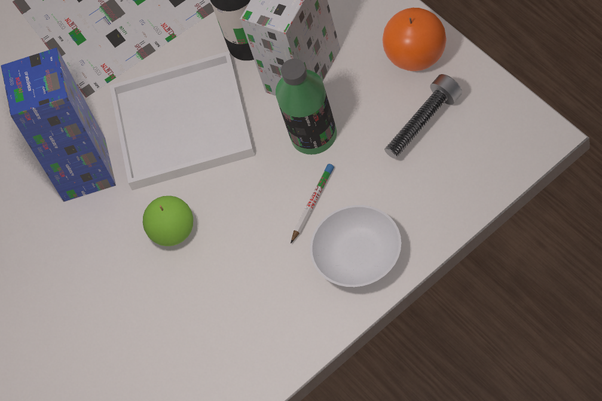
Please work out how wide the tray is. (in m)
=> approximately 0.17 meters
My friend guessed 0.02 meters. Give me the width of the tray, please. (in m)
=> approximately 0.17 meters
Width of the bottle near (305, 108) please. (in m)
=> approximately 0.06 meters
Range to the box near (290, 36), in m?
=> approximately 2.03 meters
